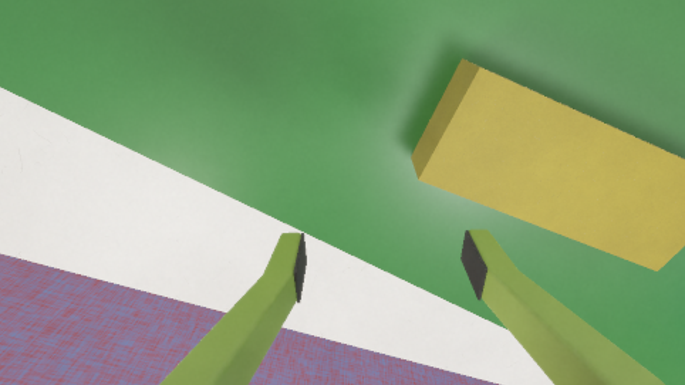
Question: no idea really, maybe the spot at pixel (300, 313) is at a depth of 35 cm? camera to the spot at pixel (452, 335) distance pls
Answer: 27 cm

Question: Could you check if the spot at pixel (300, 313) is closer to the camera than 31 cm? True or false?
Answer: True

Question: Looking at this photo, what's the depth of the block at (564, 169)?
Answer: 16 cm

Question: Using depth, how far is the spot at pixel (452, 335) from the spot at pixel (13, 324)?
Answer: 61 cm

